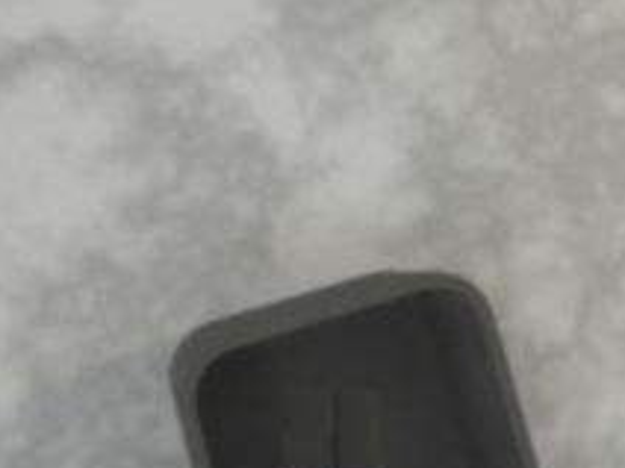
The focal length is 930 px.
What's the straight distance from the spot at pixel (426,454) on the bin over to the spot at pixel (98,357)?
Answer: 10.5 cm
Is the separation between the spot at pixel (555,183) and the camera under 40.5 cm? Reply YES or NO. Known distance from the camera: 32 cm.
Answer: YES
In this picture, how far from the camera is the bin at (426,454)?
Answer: 30.5 cm
